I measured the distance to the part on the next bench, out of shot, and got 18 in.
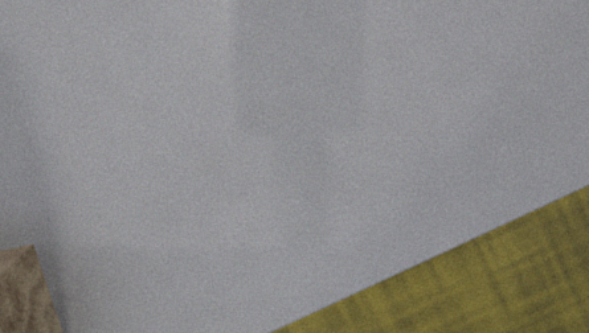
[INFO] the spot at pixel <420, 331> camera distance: 7.2 in
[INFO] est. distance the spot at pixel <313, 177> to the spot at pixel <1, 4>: 3.6 in
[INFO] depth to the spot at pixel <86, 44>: 6.4 in
